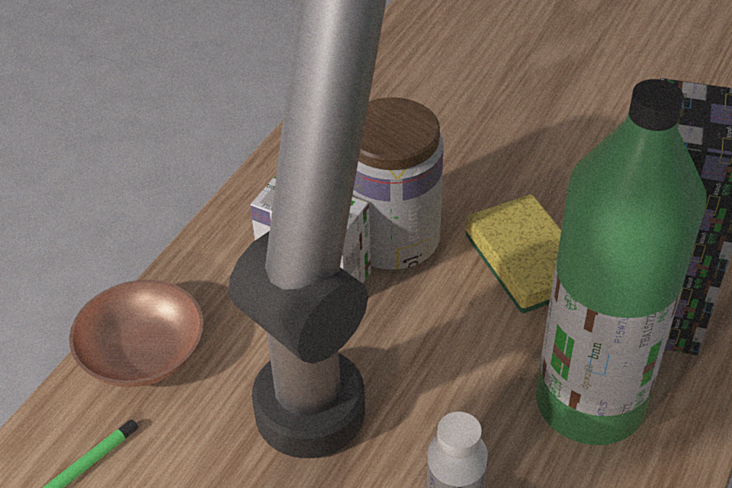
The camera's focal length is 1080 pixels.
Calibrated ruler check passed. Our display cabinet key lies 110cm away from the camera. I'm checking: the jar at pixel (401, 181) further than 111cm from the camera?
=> no
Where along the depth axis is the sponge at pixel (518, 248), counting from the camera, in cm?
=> 95cm
